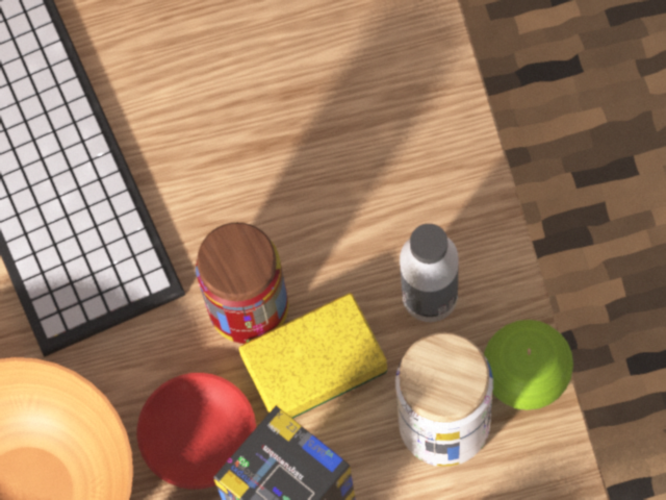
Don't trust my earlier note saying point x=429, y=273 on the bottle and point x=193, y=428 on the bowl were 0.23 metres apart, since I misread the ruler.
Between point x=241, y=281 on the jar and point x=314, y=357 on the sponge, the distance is 0.12 metres.
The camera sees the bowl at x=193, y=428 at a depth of 2.11 metres.
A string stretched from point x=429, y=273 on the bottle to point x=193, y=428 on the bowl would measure 0.25 metres.
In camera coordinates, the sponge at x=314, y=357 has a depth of 2.09 metres.
